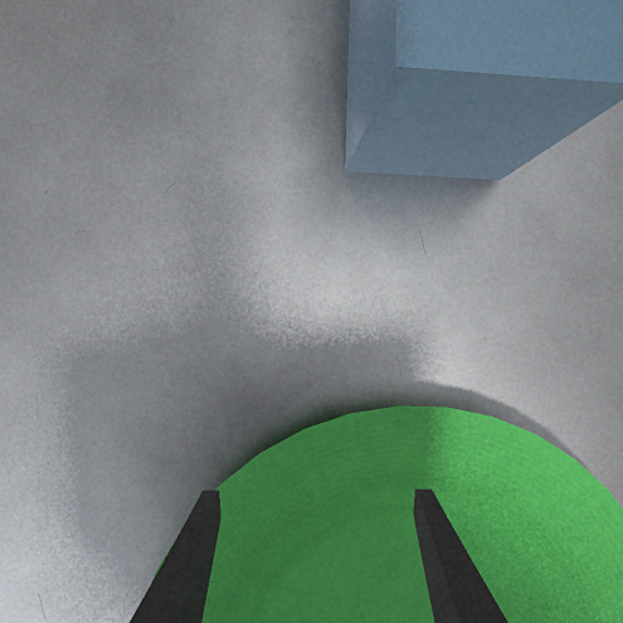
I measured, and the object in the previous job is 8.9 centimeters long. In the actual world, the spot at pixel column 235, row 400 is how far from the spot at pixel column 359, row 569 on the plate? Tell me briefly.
I get 6.2 centimeters.
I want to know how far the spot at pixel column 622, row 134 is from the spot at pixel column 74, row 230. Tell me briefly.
Looks like 17.2 centimeters.
